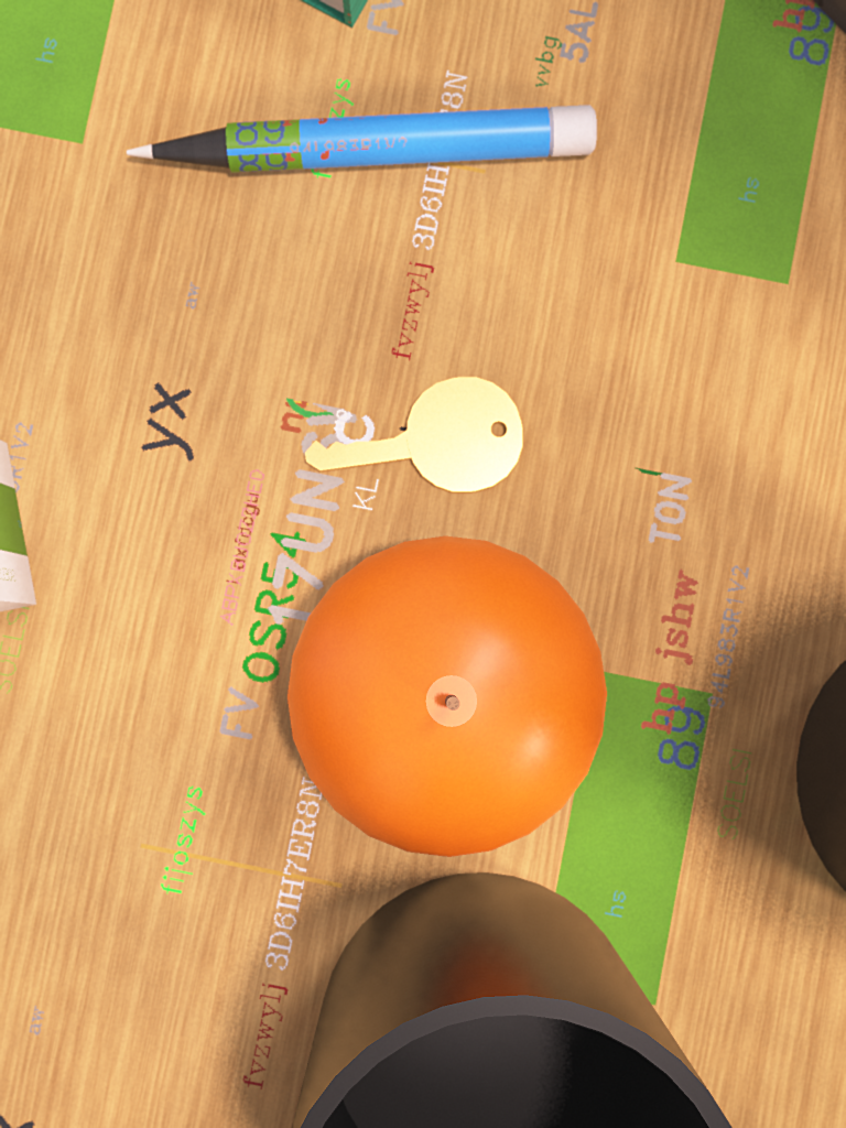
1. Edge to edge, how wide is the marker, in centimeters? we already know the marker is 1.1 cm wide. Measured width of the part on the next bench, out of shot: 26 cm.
1.1 centimetres.
